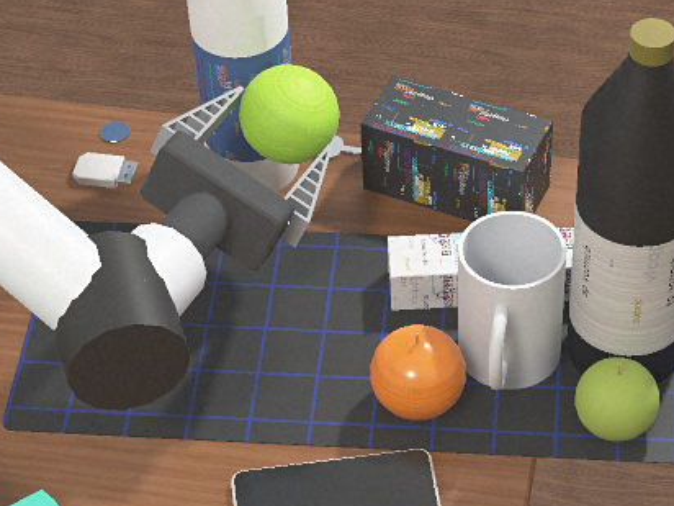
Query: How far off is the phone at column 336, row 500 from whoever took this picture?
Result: The phone at column 336, row 500 is at a depth of 1.46 metres.
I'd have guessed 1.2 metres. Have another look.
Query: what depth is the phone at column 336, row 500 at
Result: Along the camera's viewing axis, the phone at column 336, row 500 is 1.46 metres out.
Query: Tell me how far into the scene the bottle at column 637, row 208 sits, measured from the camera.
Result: In camera coordinates, the bottle at column 637, row 208 has a depth of 1.39 metres.
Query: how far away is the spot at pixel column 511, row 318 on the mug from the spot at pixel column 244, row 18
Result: Going straight from the spot at pixel column 511, row 318 on the mug to the spot at pixel column 244, row 18 covers 0.31 metres.
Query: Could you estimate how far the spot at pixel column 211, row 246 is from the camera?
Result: The depth of the spot at pixel column 211, row 246 is 1.44 metres.
